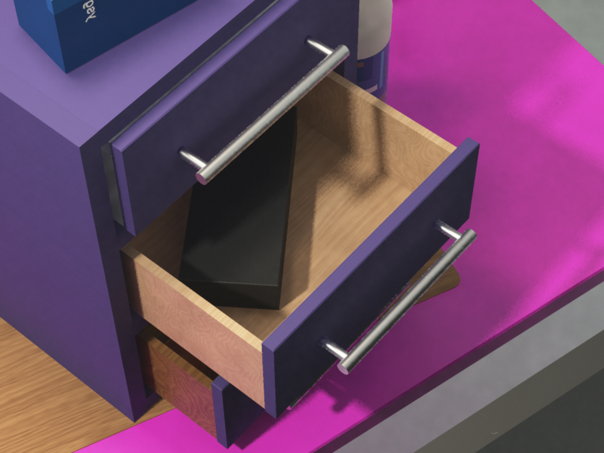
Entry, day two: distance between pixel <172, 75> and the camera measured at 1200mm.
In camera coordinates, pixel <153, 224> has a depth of 1451mm.
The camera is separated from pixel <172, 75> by 1200mm.
